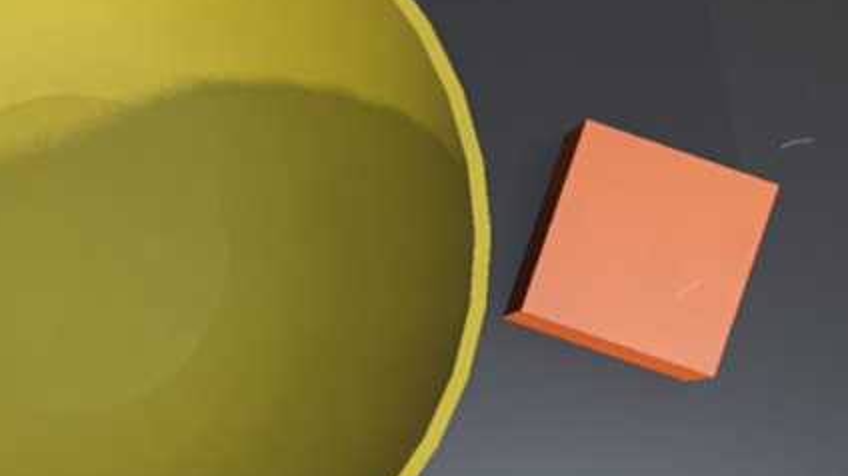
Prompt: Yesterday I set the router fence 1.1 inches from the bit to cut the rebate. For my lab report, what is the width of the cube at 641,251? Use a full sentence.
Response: The cube at 641,251 has a width of 1.8 inches.

